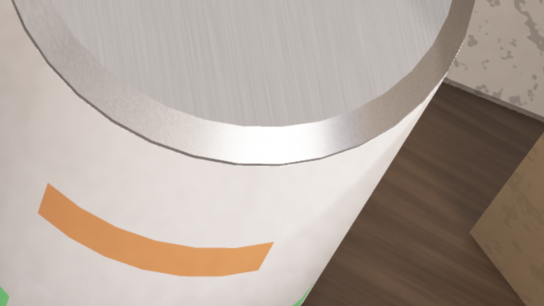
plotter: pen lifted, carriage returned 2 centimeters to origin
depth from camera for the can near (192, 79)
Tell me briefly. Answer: It's about 38.1 centimeters away.
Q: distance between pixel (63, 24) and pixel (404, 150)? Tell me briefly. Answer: roughly 14 centimeters
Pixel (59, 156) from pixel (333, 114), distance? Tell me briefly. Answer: ~4.5 centimeters
